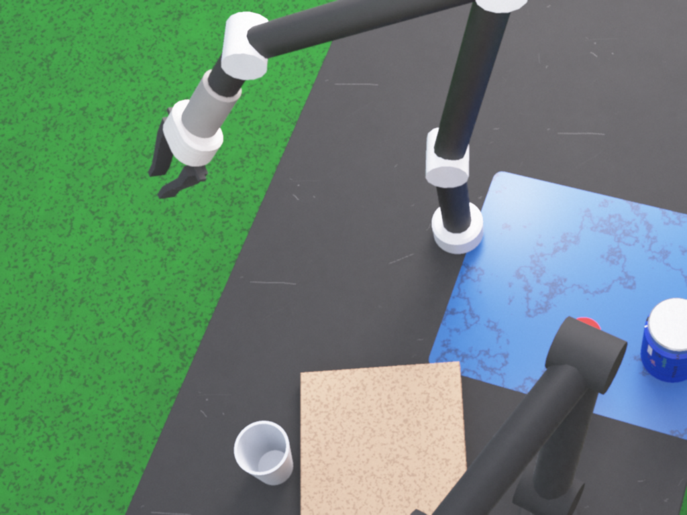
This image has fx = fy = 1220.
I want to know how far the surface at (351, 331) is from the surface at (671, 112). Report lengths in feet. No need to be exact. 2
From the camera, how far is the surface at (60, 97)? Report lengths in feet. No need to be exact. 10
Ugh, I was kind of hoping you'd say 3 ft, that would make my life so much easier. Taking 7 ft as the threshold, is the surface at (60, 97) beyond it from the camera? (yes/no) Yes
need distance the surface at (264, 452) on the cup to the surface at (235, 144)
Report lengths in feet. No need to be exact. 4
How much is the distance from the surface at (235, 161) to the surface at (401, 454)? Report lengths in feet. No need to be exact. 5
